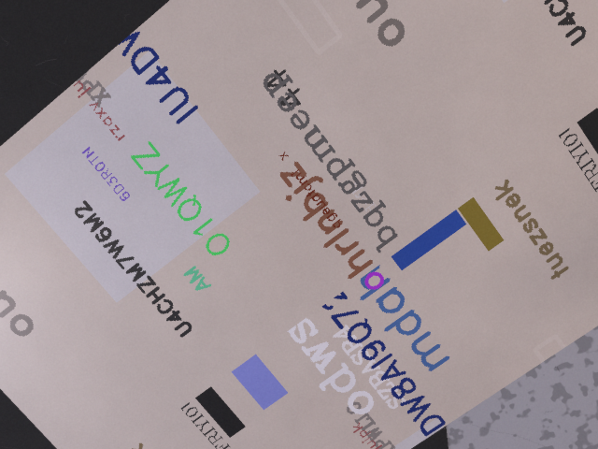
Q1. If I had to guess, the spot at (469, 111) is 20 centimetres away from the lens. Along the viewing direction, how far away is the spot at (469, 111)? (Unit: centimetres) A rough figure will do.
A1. 19 centimetres from the camera.

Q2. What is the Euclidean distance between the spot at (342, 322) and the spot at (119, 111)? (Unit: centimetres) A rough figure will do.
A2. About 13 centimetres apart.

